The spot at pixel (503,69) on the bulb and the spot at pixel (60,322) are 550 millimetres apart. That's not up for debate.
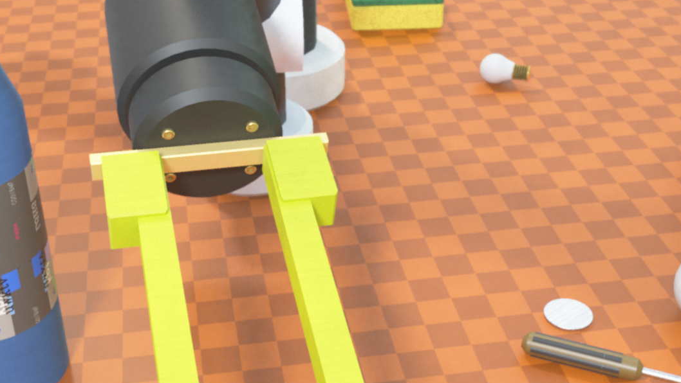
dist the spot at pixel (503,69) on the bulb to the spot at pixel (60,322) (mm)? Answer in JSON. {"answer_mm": 550}
